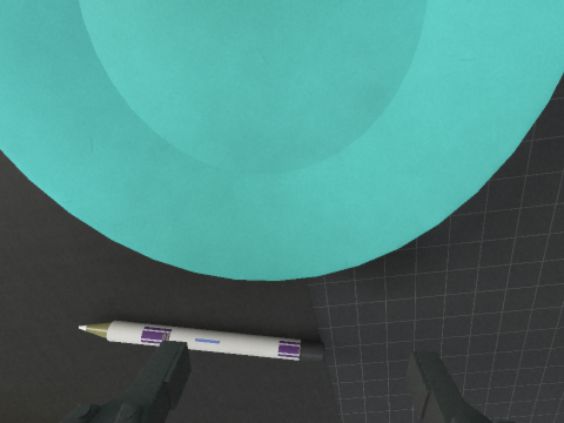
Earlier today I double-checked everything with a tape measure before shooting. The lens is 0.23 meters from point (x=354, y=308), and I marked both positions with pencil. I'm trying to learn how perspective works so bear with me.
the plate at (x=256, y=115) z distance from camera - 0.17 meters
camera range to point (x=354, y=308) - 0.23 meters
